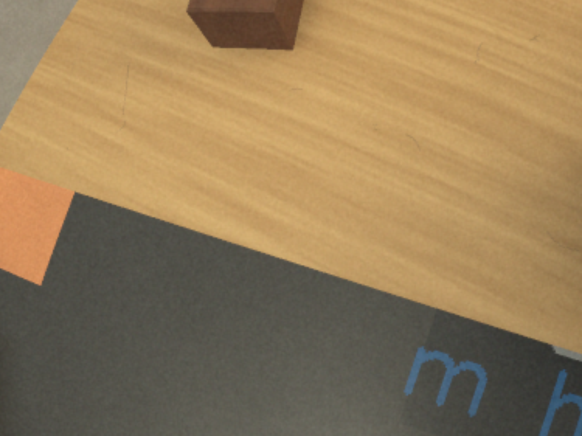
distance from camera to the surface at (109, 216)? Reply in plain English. Seen from the camera, the surface at (109, 216) lies at a depth of 184 millimeters.
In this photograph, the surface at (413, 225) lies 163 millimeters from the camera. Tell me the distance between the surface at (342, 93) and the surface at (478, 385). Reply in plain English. Measured in 3D, the distance from the surface at (342, 93) to the surface at (478, 385) is 83 millimeters.
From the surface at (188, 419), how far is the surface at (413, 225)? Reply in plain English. As the crow flies, the surface at (188, 419) to the surface at (413, 225) is 75 millimeters.
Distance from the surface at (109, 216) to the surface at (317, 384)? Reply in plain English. The surface at (317, 384) and the surface at (109, 216) are 75 millimeters apart.
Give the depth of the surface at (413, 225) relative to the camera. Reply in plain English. Measured from the camera, the surface at (413, 225) is 163 millimeters away.
